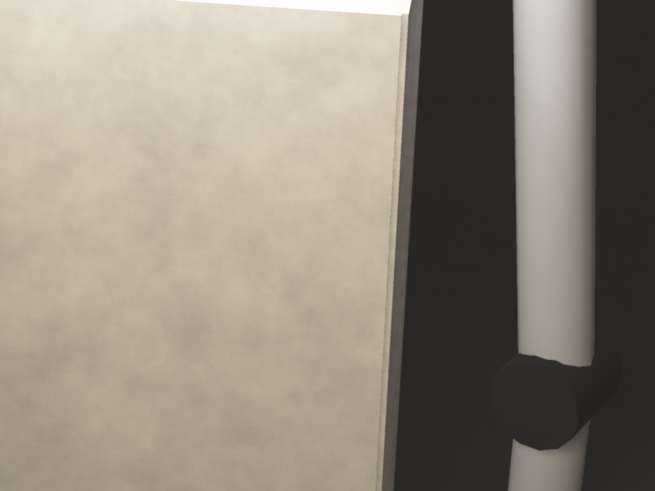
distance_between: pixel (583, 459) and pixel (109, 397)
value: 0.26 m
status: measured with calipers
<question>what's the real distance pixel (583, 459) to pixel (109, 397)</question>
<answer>0.26 m</answer>
